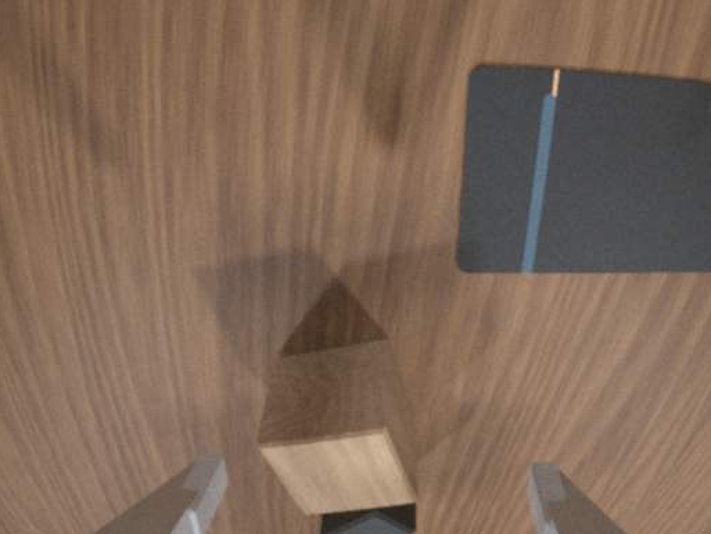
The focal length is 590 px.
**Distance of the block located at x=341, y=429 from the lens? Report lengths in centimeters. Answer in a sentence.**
Seen from the camera, the block located at x=341, y=429 lies at a depth of 14.1cm.

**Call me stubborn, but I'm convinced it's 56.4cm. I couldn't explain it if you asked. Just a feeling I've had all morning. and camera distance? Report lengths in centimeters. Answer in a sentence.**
The block located at x=341, y=429 is at a depth of 14.1cm.

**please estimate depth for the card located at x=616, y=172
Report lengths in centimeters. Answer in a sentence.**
The card located at x=616, y=172 is at a depth of 13cm.

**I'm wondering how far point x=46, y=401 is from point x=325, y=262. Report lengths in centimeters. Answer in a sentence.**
Between point x=325, y=262 and point x=46, y=401, the distance is 12.6cm.

